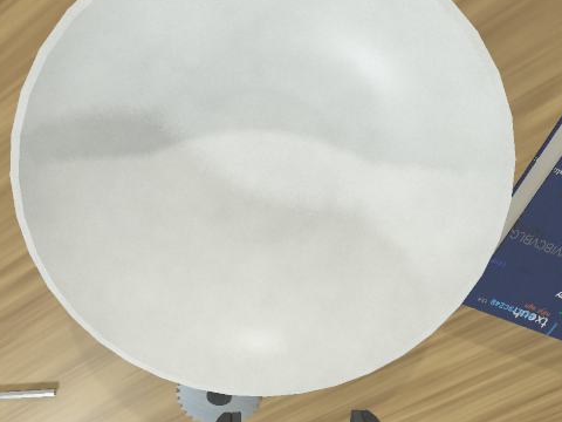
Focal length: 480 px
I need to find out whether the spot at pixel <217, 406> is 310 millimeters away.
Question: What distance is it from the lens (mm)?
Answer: ~251 millimeters

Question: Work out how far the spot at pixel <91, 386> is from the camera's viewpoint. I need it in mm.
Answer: ~270 millimeters

